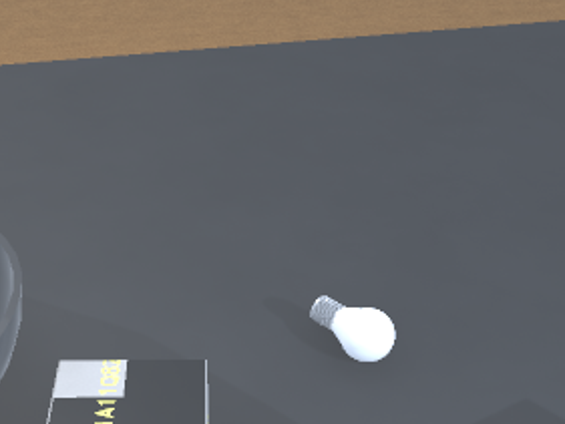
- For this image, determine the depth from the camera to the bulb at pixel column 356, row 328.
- ~13.9 inches
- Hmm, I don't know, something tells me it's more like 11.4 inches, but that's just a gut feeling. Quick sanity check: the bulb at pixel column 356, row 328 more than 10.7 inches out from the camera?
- Yes
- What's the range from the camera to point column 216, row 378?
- ~13.8 inches
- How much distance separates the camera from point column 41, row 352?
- ~14.2 inches
